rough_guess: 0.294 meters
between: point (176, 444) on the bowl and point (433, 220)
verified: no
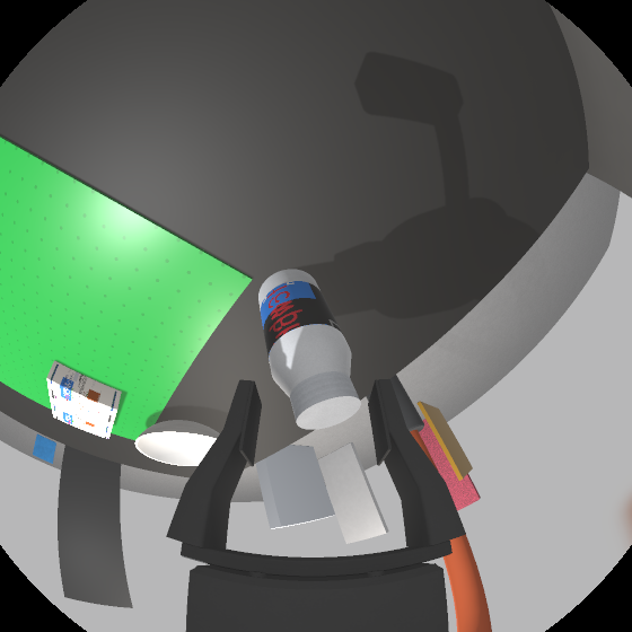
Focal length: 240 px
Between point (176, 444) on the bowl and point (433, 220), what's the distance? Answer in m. About 0.376 meters apart.
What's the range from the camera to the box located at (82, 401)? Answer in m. It's roughly 0.14 meters from the lens.
